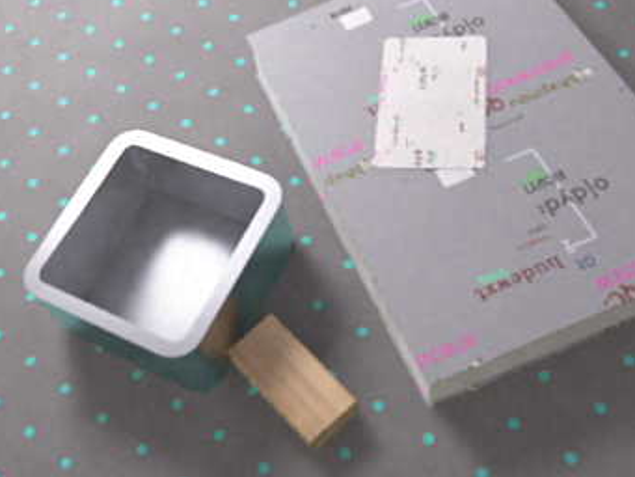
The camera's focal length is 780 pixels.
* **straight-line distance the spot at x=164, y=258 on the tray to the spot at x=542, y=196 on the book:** 20 centimetres
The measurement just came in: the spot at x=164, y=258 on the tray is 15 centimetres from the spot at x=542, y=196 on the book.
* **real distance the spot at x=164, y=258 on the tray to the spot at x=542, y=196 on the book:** 15 centimetres
